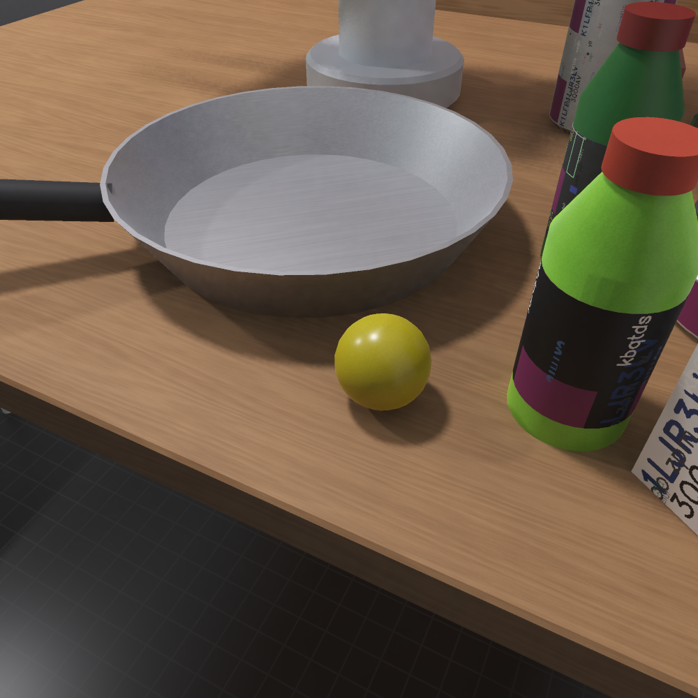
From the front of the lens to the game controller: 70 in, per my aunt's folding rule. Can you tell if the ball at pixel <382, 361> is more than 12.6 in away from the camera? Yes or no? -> No.
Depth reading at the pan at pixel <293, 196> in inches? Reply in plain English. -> It's about 16.3 in away.
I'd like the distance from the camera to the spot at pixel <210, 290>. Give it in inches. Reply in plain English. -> Looks like 12.6 in.
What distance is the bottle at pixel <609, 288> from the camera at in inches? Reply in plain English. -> Around 8.1 in.
